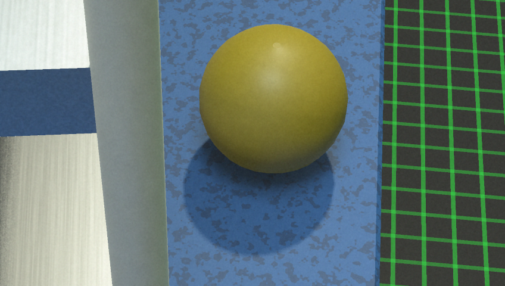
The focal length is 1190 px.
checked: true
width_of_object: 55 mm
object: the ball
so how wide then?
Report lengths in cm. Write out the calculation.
Physical span ≈ 5.5 cm (from the question)
No estimate is needed, so the answer is 5.5 cm.
